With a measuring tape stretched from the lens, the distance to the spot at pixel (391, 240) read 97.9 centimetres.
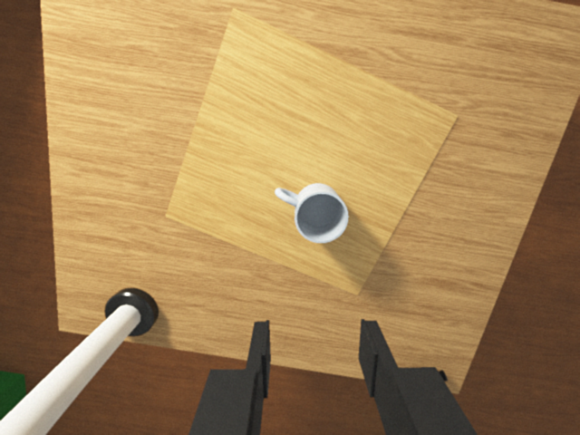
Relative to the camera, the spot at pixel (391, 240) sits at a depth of 97.9 centimetres.
